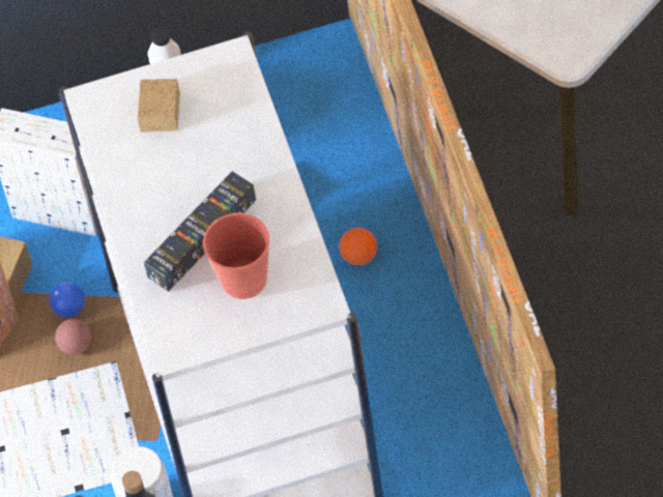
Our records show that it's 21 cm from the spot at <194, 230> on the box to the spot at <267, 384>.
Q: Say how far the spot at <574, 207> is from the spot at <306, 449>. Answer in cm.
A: Approximately 128 cm.
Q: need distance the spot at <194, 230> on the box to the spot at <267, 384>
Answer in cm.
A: 21 cm.
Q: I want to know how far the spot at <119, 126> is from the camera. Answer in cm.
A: Approximately 381 cm.
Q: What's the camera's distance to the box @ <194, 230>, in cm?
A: Approximately 368 cm.
